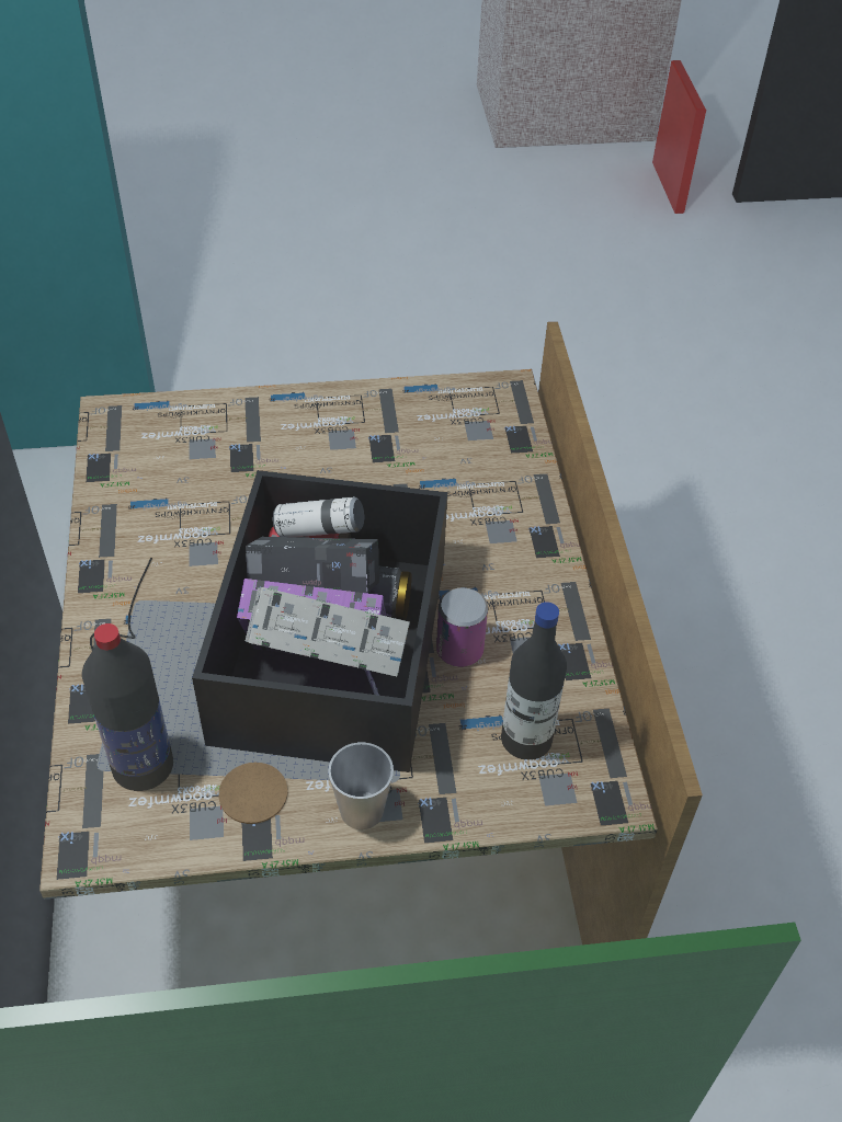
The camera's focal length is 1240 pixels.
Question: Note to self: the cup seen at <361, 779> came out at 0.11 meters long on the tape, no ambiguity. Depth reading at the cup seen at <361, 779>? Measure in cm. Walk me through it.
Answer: Actual span ≈ 11.0 cm, as given
Edges: (361, 742), (361, 828)
Span in pixels = 828 − 742 = 86 px
Depth = focal length × actual span / span in pixels = 1240 × 11.0 / 86 = 158.6 cm
